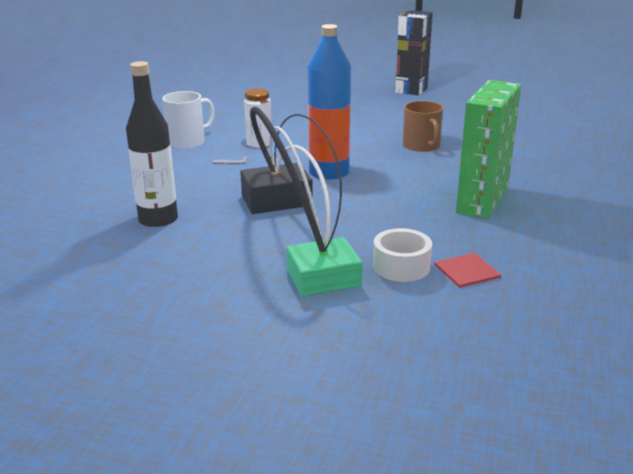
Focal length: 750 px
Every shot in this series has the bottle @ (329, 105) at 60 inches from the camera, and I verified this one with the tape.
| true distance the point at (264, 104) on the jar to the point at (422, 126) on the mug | 14.2 inches |
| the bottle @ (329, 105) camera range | 60 inches |
